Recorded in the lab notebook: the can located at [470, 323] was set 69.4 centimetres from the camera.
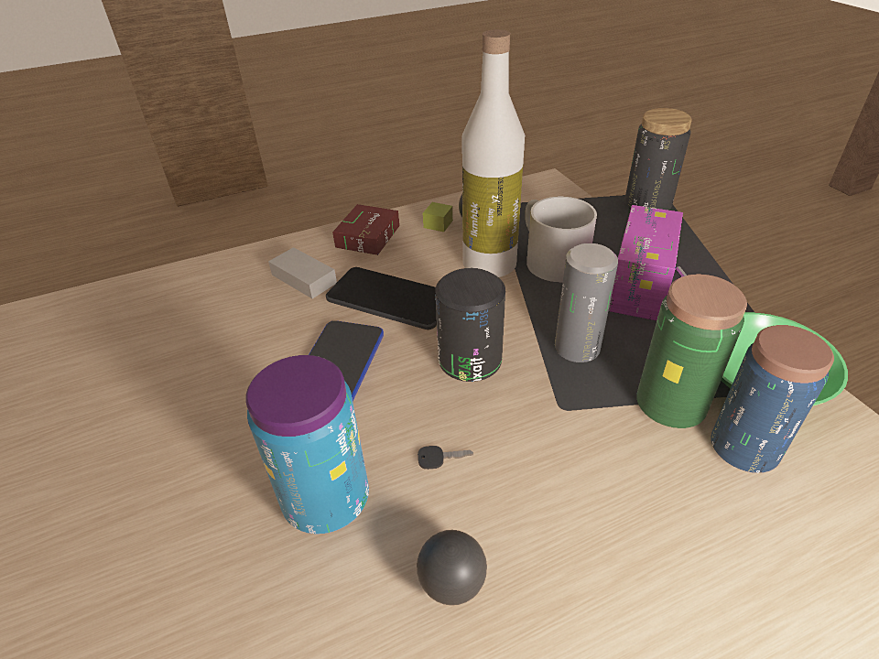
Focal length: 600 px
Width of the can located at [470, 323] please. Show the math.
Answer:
Depth ≈ 69.4 cm, as given
Endpoints: (437, 324), (503, 324)
Apparent size = 503 - 437 = 66 px
True size = depth × apparent size / focal length = 69.4 × 66 / 600 = 7.6 cm
